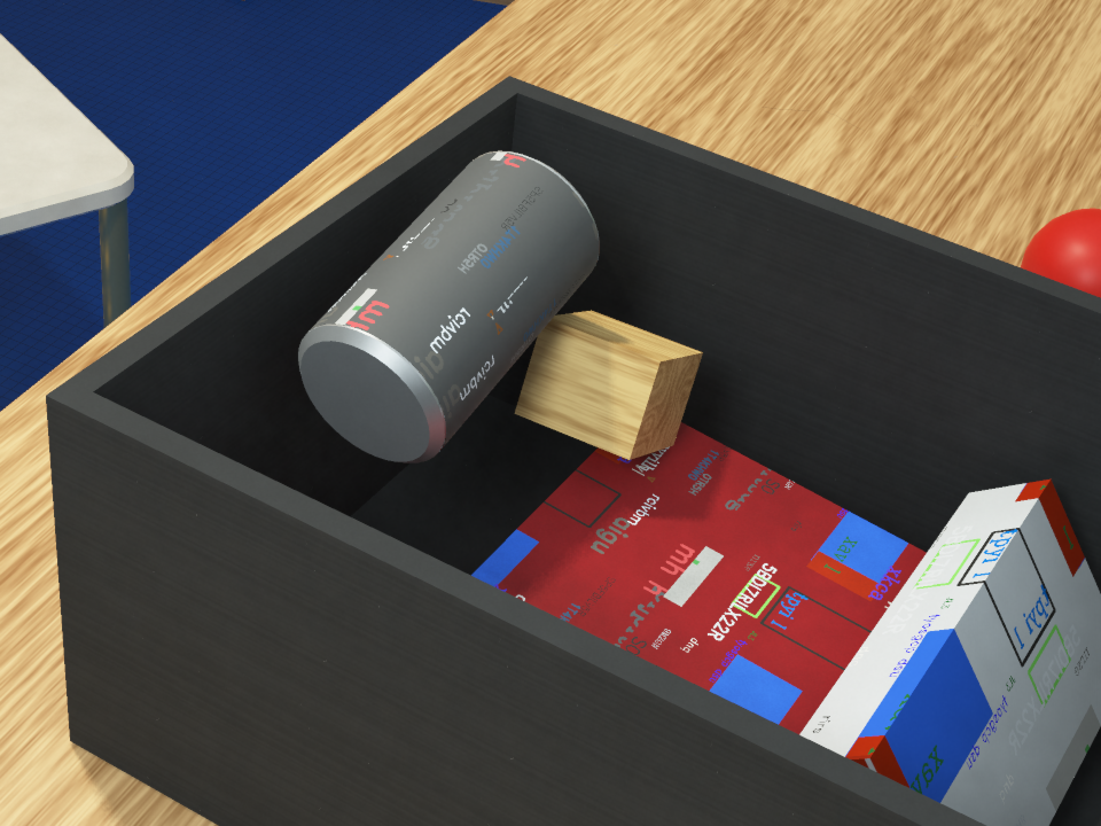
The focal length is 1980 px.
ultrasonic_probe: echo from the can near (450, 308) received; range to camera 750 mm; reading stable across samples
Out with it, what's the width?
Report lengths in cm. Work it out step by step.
Depth = 75.0 cm (from the question)
Opposite edges: (390, 247), (513, 364)
Apparent size = sqrt((513 - 390)^2 + (364 - 247)^2) = 170 px
Real size = depth * apparent size / focal length = 75.0 * 170 / 1980 = 6.4 cm
